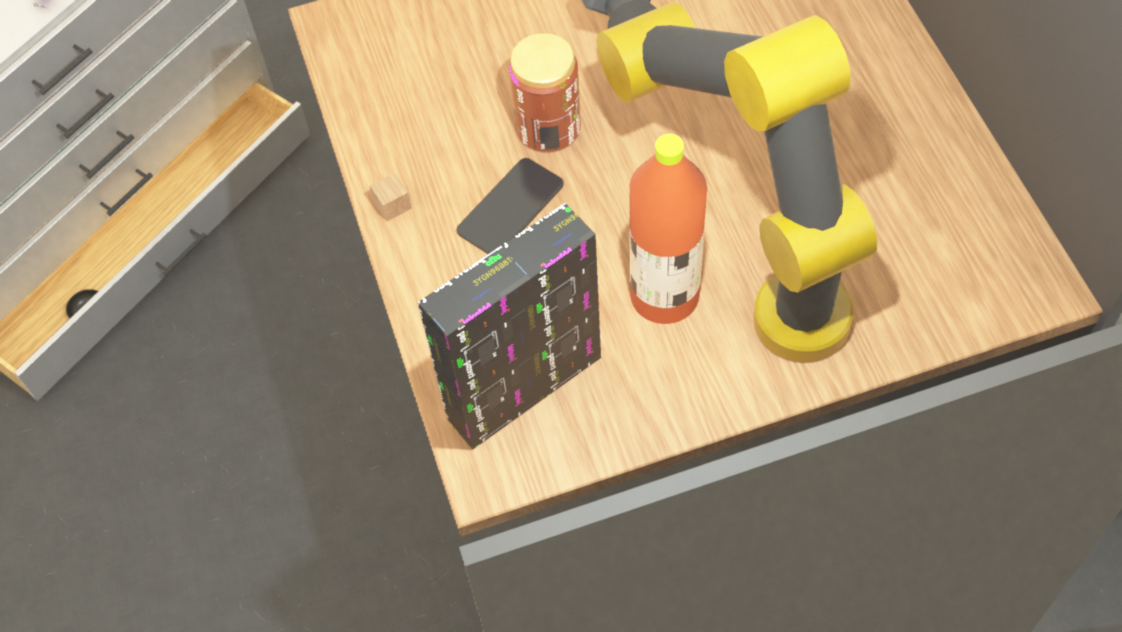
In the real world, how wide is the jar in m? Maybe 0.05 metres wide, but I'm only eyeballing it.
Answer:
0.09 metres.
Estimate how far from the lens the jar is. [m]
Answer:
1.85 metres.
